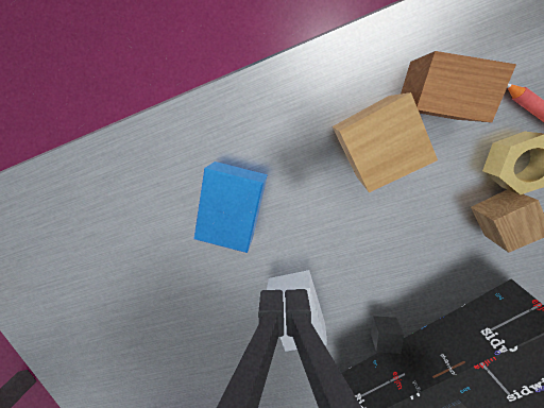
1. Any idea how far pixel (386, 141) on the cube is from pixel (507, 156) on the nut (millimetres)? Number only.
97
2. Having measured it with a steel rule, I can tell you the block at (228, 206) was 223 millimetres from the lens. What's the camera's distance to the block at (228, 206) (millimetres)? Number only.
223
